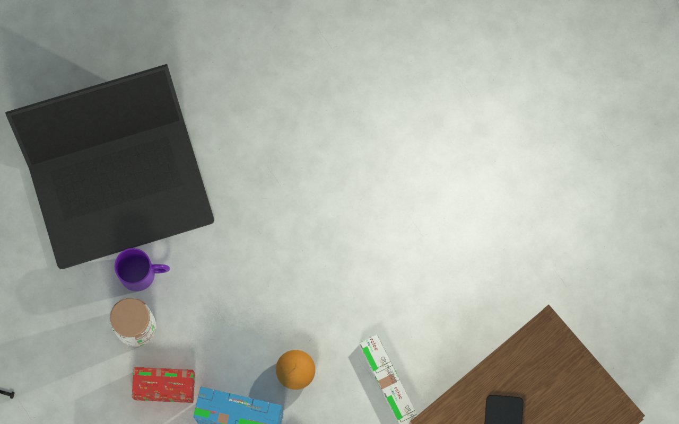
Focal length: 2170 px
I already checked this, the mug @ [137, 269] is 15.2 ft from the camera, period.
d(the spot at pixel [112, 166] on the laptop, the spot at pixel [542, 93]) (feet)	3.1
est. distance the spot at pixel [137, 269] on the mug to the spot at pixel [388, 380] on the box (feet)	1.9
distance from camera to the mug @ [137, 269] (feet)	15.2
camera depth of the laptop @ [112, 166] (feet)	15.3
